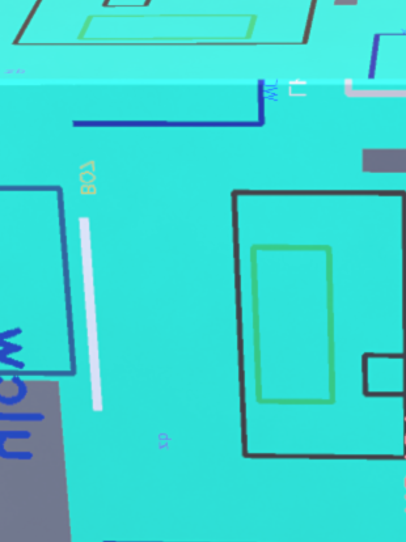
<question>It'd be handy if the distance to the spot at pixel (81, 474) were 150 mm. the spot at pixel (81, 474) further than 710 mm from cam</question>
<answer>No.</answer>
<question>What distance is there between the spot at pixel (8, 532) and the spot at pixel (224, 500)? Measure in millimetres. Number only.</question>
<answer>46</answer>
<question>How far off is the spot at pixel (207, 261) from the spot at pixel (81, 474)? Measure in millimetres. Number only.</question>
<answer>55</answer>
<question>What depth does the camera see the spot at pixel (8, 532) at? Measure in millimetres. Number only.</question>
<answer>492</answer>
